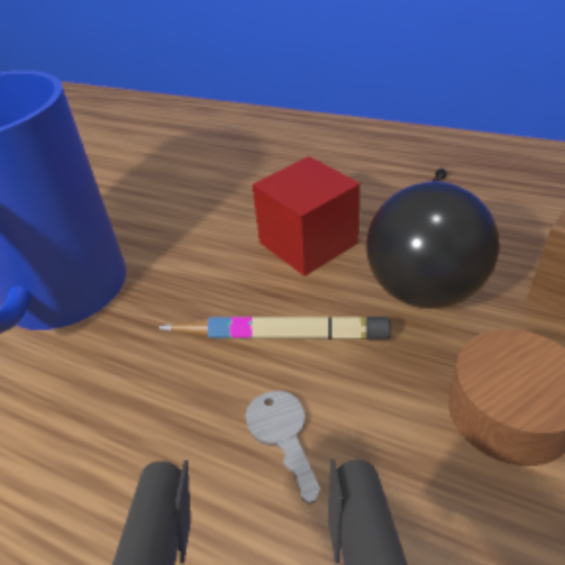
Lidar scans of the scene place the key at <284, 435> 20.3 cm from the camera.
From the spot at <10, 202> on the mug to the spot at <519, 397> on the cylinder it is 20.6 cm.
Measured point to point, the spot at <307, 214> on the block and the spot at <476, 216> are 7.4 cm apart.
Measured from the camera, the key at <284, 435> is 20.3 cm away.
